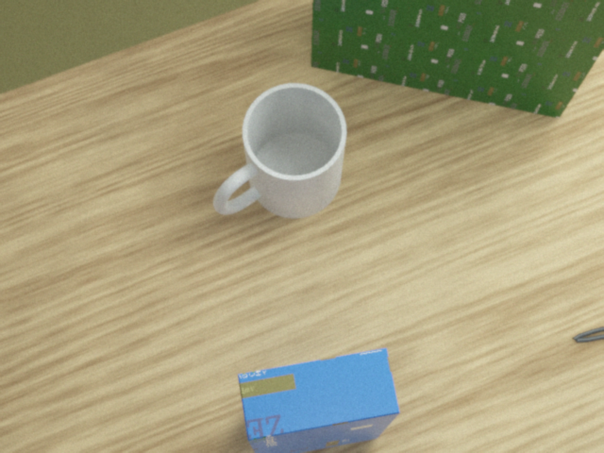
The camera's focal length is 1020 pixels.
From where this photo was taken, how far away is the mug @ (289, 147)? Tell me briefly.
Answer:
Depth: 0.808m.
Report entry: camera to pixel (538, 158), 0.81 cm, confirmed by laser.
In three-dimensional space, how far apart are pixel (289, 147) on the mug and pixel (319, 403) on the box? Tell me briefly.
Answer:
Somewhere around 0.28m.
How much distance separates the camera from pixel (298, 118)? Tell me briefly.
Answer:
Somewhere near 0.782m.
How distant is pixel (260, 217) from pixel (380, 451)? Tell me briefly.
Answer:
About 0.2m apart.
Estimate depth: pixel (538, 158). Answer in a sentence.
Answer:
Roughly 0.81m. The 0.81 cm figure must have the wrong number or unit.
